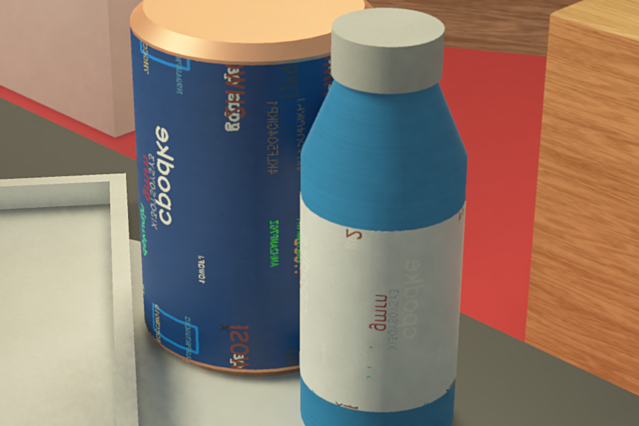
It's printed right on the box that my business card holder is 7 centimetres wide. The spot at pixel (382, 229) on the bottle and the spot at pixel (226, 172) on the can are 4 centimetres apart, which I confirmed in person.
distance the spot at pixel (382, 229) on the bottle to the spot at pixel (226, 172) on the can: 4 centimetres
